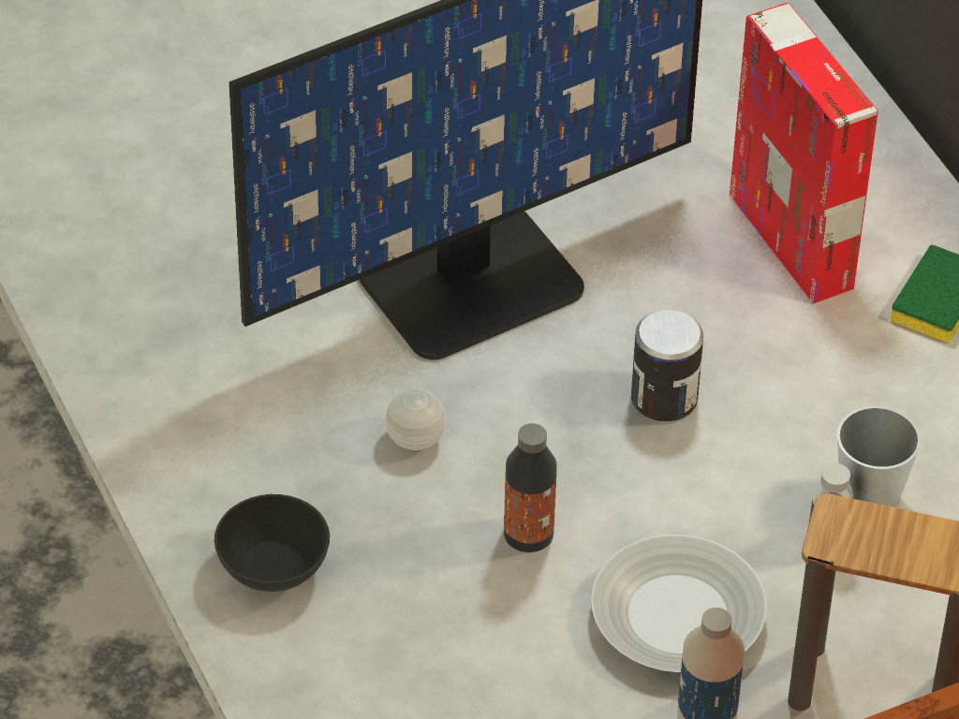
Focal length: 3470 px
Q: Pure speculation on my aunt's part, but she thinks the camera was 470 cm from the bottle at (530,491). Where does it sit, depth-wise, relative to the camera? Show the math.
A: Actual size ~ 5.4 cm
Opposite edges: (504, 486), (556, 488)
Apparent size = sqrt((556 - 504)**2 + (488 - 486)**2) = 52 px
Depth = focal length * actual size / apparent size = 3470 * 5.4 / 52 = 360.3 cm
